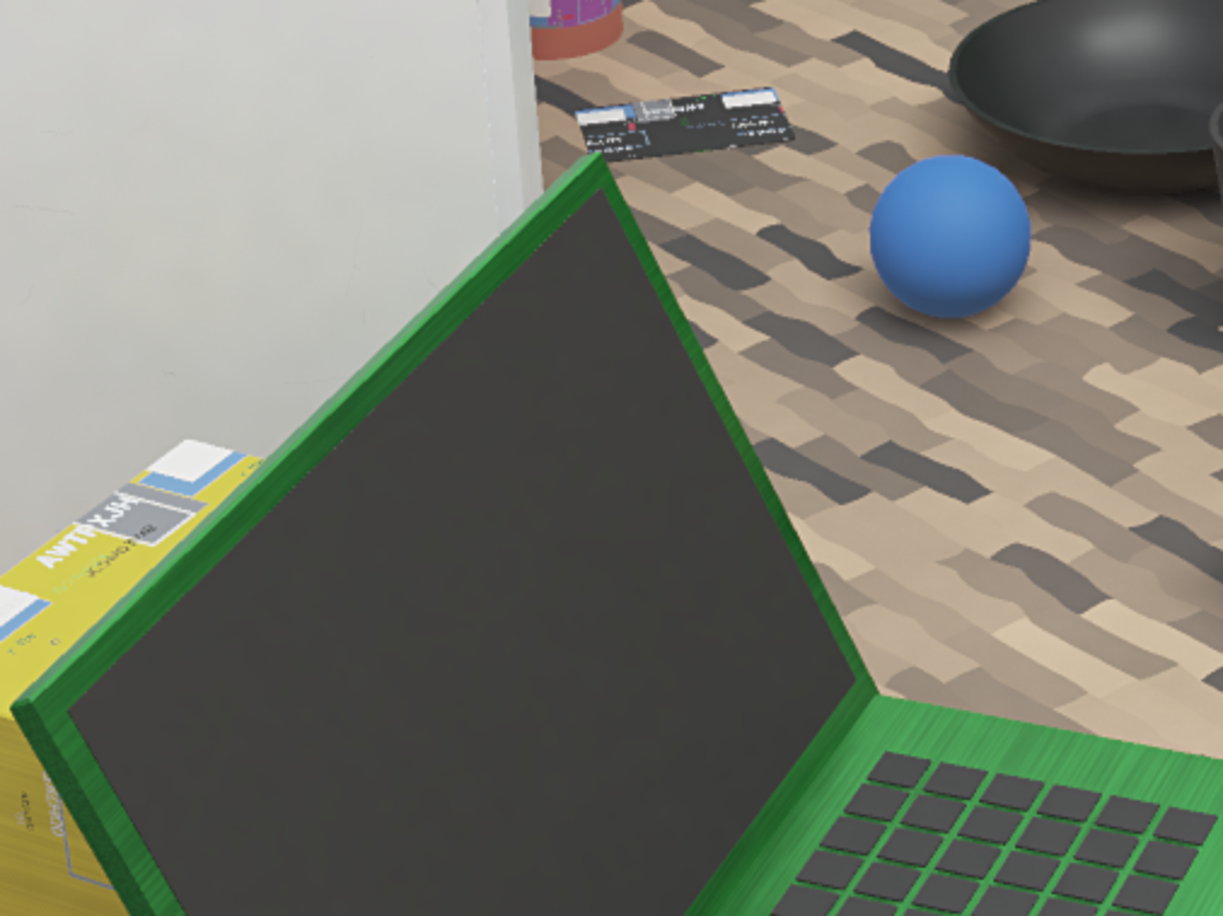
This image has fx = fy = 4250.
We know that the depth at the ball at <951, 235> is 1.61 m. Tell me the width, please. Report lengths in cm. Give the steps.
Distance: about 161.0 cm (given)
Edge pixels: (878, 201), (1021, 272)
Size in the image = sqrt((1021 - 878)^2 + (272 - 201)^2) = 160 px
Real size = distance * size in the image / focal length = 161.0 * 160 / 4250 = 6.1 cm
